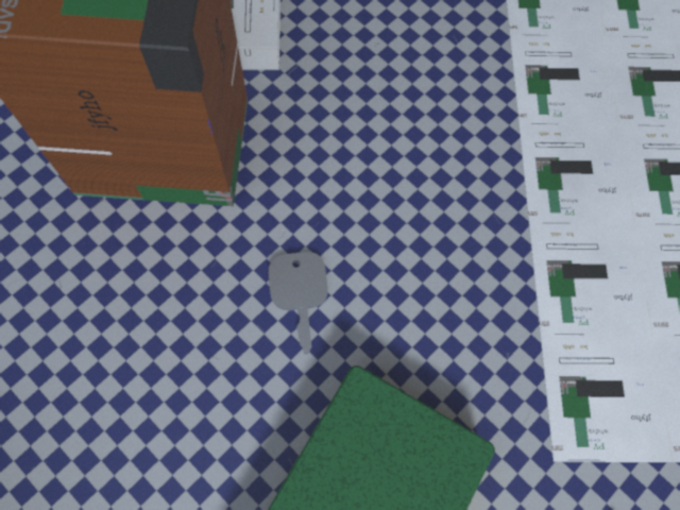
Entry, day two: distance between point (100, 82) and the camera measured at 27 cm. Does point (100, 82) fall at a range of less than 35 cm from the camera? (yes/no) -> Yes
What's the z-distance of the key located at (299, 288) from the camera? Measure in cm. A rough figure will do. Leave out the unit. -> 35
